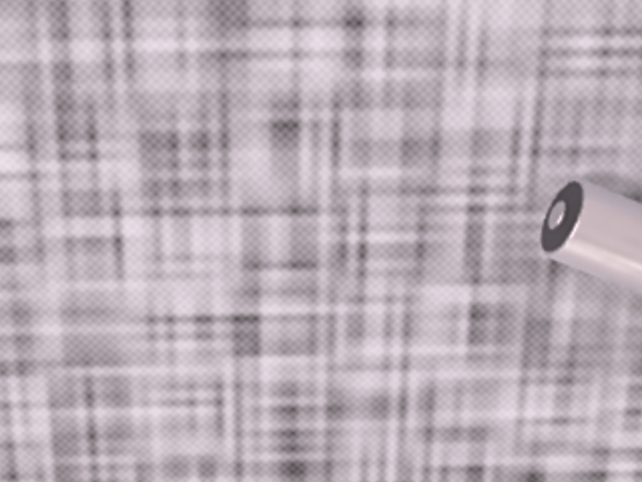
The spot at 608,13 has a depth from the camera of 25cm.
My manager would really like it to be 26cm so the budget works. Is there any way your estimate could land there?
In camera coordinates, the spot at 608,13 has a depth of 25cm.
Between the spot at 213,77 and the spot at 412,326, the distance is 7cm.
